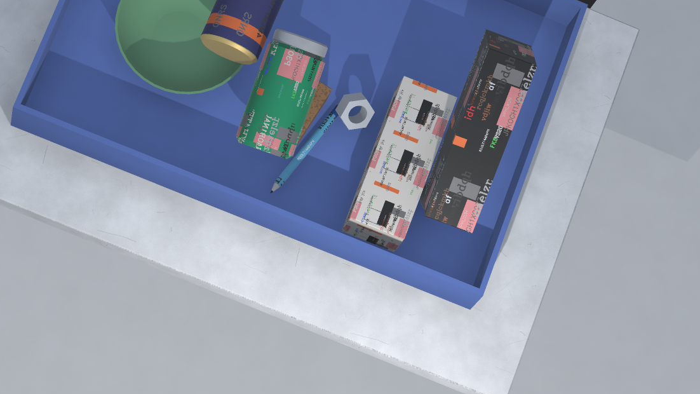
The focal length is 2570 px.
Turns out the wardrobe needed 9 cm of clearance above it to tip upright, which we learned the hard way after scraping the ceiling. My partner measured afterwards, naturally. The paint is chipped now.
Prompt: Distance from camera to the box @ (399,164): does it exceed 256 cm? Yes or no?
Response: Yes

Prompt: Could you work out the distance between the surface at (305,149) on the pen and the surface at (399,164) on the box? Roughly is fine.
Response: About 12 cm

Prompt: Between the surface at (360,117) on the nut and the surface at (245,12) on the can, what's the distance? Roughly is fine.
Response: About 21 cm

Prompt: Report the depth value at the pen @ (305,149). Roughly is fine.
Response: About 314 cm

